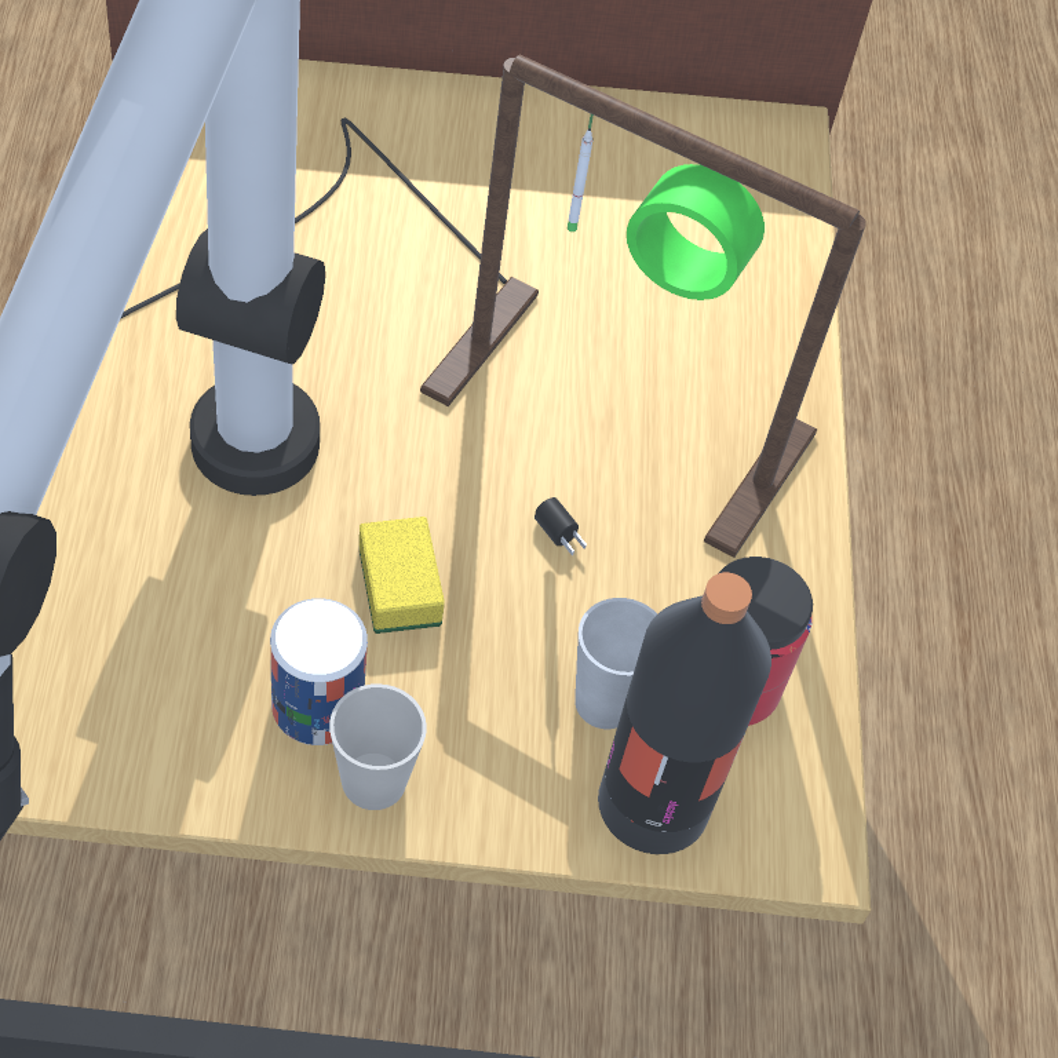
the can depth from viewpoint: 1.43 m
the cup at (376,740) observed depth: 1.5 m
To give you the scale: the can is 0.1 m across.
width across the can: 0.1 m
